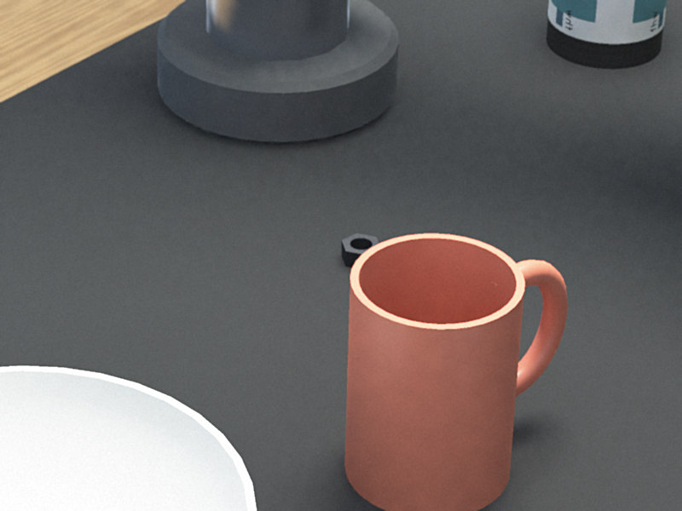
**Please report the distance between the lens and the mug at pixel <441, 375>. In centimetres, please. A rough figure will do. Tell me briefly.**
The mug at pixel <441, 375> has a depth from the camera of 82 cm.

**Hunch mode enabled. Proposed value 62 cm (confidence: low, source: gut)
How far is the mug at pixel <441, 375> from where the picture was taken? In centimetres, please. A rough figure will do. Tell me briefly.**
Along the camera's viewing axis, the mug at pixel <441, 375> is 82 cm out.

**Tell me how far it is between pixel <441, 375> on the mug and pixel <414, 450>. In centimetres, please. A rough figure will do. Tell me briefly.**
As the crow flies, pixel <441, 375> on the mug to pixel <414, 450> is 4 cm.

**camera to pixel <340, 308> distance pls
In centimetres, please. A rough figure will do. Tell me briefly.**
The distance between the lens and pixel <340, 308> is 98 cm.

